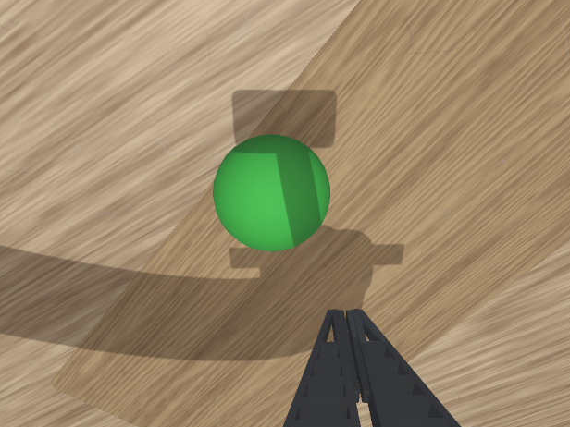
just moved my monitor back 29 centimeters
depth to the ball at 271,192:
16.6 centimeters
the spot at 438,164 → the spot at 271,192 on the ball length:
11.4 centimeters
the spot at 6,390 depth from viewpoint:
29.9 centimeters
